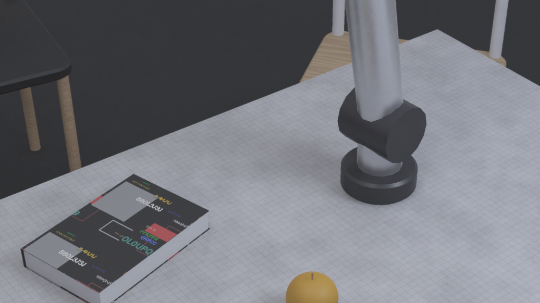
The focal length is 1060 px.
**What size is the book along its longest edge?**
About 0.2 m, I think.

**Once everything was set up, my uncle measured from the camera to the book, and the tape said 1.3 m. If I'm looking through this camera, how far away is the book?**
The camera is 1.3 m from the book.

